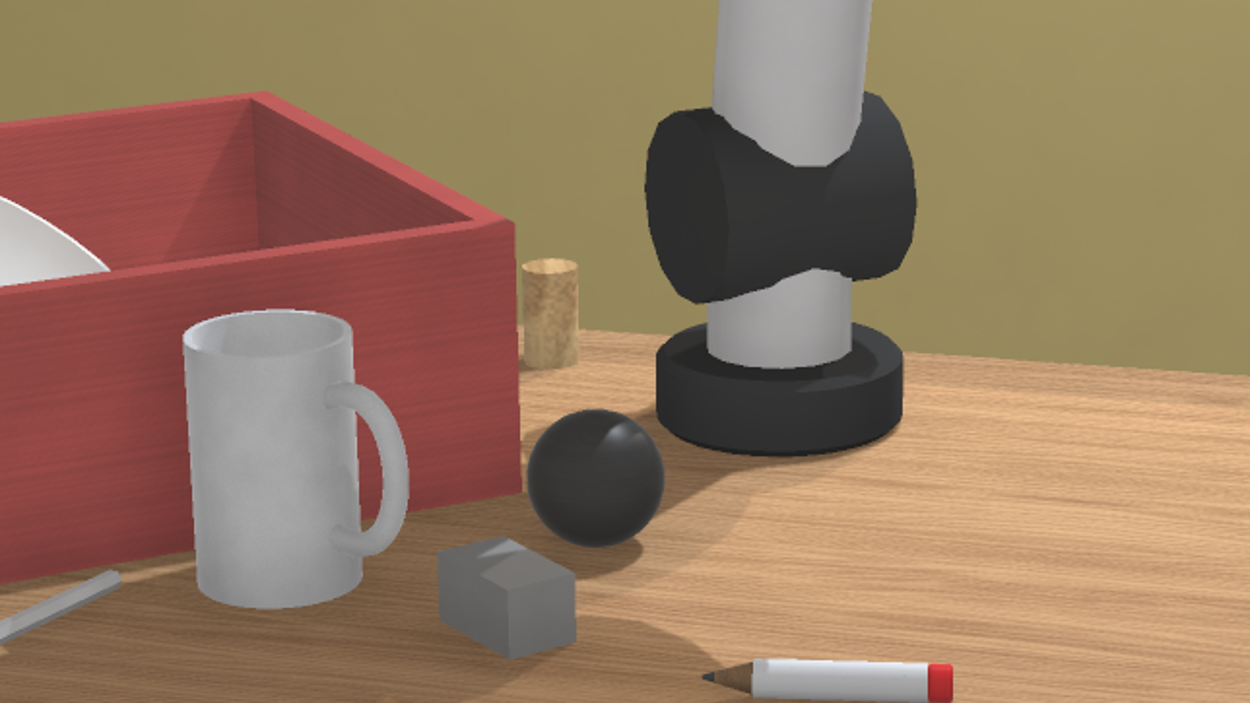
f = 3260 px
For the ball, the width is 5.4 cm.
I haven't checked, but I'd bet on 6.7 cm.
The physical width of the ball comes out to 5.4 cm.
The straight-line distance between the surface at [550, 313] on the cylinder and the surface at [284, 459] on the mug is 32.7 cm.
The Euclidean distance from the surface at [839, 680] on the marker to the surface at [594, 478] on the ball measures 17.2 cm.
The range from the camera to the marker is 117.4 cm.
